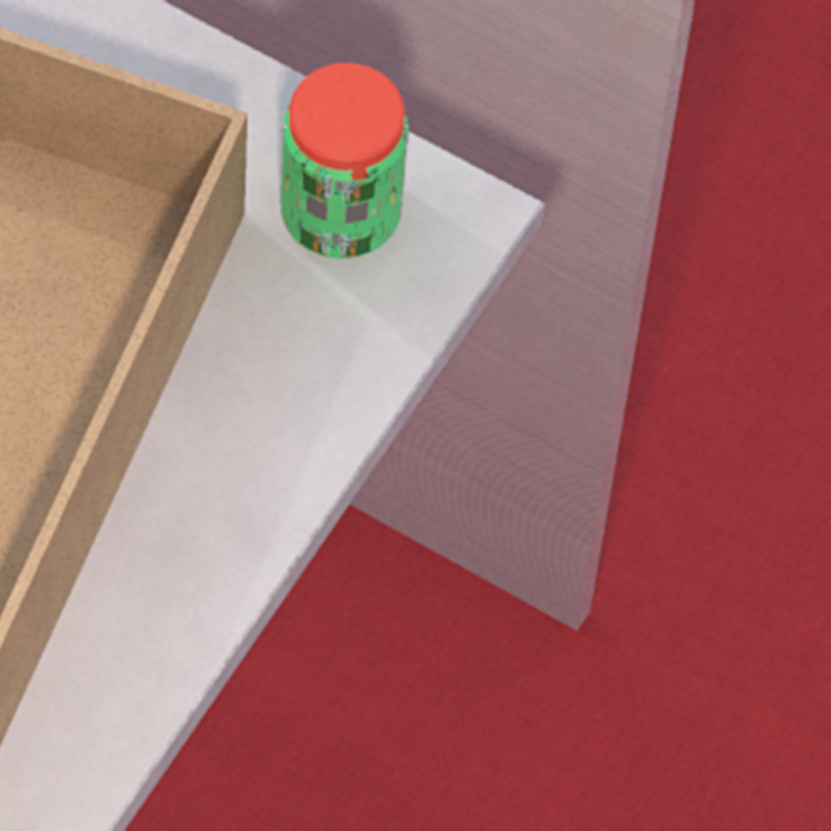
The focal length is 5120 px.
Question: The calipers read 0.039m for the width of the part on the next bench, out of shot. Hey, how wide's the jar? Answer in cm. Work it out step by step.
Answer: Depth: about 309.7 cm
Opposite edges: (283, 157), (404, 162)
Span in the image = sqrt((404 - 283)^2 + (162 - 157)^2) = 121 px
Real span = depth * span in the image / focal length = 309.7 * 121 / 5120 = 7.3 cm
